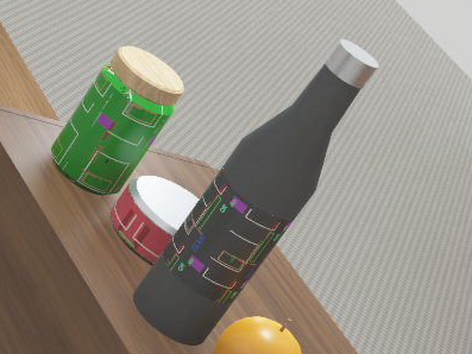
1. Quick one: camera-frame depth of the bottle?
1013 millimetres, roughly.
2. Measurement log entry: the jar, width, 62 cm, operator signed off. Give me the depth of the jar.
That's 1145 millimetres.
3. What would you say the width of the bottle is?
58 millimetres
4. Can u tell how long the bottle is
around 234 millimetres
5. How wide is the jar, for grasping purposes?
Roughly 62 millimetres. The 62 cm figure must have the wrong number or unit.
